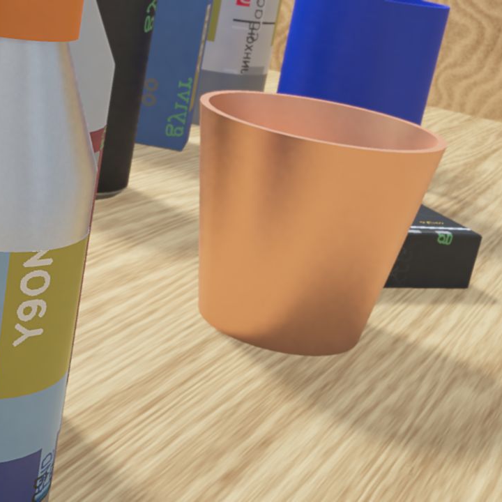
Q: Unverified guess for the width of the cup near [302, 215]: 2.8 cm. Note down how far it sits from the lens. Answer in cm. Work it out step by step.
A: Actual size ≈ 7.2 cm
Edge pixels: (199, 206), (401, 246)
Size in the image = √((401 - 199)² + (246 - 206)²) = 206 px
Focal length ≈ 1020 px
Distance from the camera = focal length · actual size / size in the image = 1020 · 7.2 / 206 = 35.7 cm
